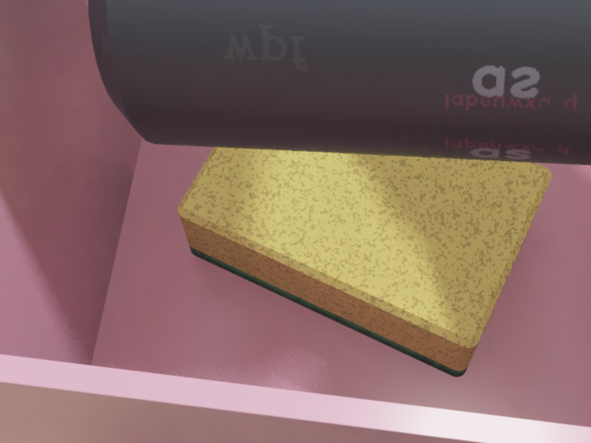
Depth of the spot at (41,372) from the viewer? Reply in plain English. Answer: It's roughly 164 millimeters from the lens.
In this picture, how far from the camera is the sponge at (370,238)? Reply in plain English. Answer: Depth: 310 millimeters.
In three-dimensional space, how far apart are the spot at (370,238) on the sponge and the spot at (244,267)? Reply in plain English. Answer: Straight line: 45 millimeters.
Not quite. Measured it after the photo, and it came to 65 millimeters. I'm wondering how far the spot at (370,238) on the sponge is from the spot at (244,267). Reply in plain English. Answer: The answer is 65 millimeters.
